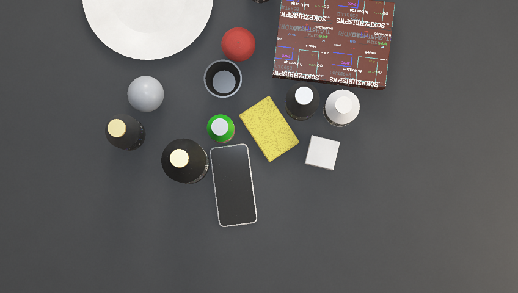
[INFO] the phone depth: 2.65 m
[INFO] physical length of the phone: 0.15 m
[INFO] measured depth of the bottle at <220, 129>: 2.54 m
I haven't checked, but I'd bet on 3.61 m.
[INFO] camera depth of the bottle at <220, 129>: 2.54 m
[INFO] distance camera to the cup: 2.66 m
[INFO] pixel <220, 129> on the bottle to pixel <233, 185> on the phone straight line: 0.15 m
